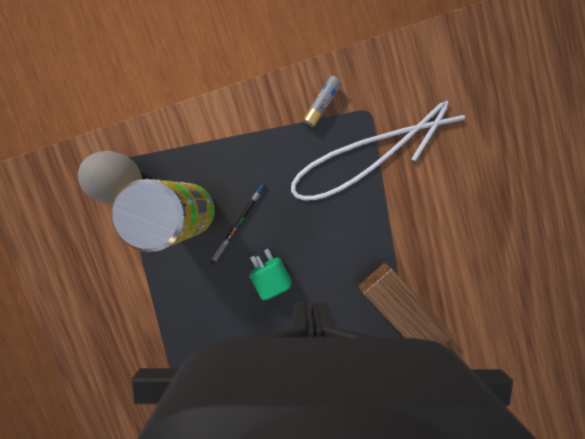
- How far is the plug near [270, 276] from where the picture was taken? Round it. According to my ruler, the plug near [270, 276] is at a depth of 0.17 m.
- 0.17 m
